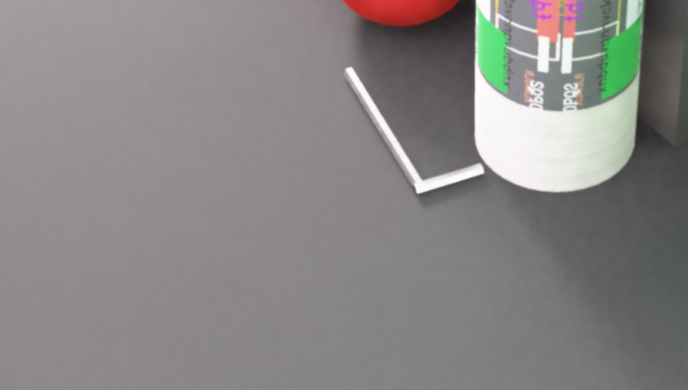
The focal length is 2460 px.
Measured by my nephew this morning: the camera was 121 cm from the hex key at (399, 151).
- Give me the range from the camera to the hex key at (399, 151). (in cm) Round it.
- 121 cm
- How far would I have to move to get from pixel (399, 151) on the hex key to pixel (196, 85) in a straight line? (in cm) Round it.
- about 12 cm
